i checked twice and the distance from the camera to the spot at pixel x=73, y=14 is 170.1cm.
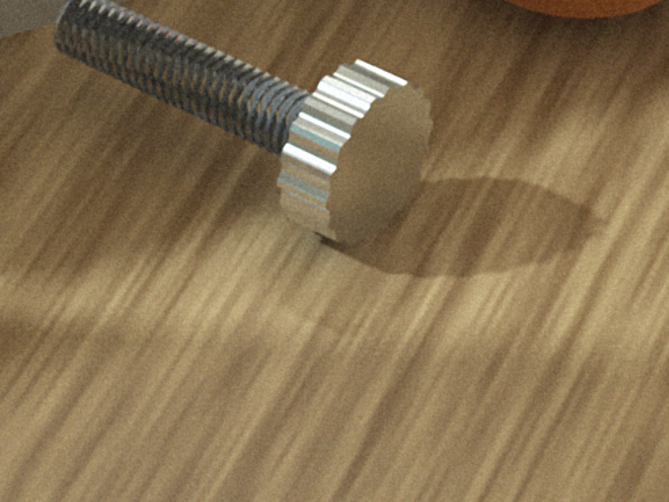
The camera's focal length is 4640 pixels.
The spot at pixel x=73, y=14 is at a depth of 170.1cm.
